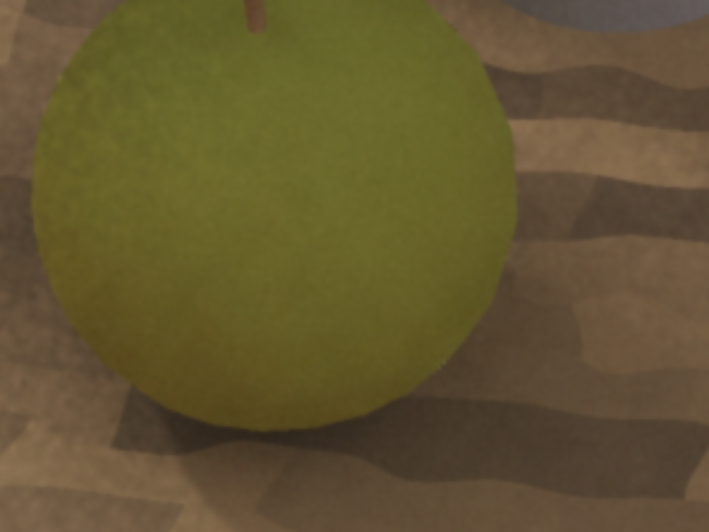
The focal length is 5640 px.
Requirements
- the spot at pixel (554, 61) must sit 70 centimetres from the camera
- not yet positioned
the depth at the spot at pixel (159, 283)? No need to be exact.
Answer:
about 72 centimetres
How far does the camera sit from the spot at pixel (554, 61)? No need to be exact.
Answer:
about 80 centimetres
